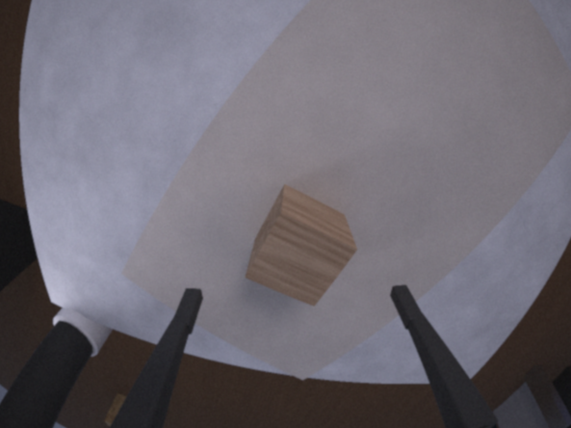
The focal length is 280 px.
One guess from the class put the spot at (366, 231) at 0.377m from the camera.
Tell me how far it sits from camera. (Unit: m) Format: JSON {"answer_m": 0.255}
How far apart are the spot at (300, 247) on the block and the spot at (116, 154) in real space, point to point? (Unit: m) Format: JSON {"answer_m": 0.191}
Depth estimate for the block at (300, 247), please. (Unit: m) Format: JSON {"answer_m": 0.194}
